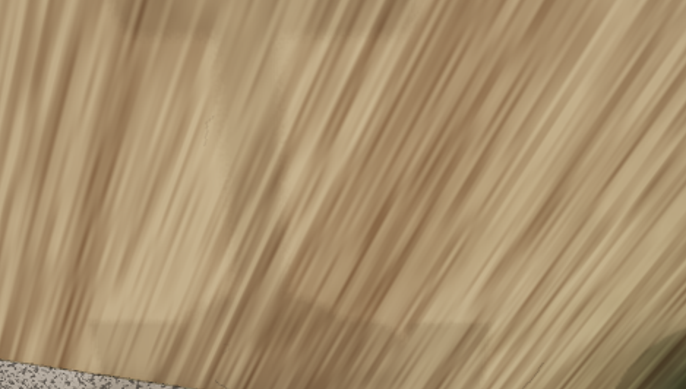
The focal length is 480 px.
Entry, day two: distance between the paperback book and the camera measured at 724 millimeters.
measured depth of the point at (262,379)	157 millimeters.
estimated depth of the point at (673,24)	125 millimeters.
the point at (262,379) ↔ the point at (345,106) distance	93 millimeters.
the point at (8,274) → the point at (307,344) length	93 millimeters.
